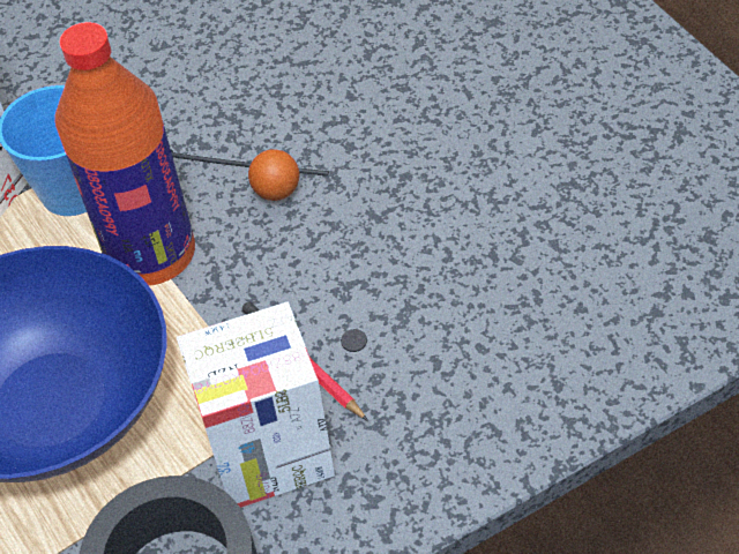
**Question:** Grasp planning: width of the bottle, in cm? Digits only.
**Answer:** 6.8

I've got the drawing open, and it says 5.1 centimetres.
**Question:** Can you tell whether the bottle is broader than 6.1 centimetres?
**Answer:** no

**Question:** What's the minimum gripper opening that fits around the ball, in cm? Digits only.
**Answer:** 2.9

